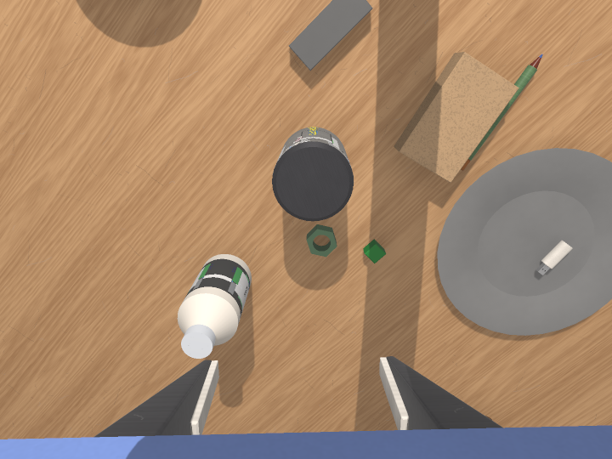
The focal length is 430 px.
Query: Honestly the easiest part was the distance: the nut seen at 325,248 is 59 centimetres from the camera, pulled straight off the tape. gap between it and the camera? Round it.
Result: 59 centimetres.
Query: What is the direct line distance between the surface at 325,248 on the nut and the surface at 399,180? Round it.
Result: 13 centimetres.
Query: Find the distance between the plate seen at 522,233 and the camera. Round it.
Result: 58 centimetres.
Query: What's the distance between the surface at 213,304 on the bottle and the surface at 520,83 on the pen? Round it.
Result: 44 centimetres.
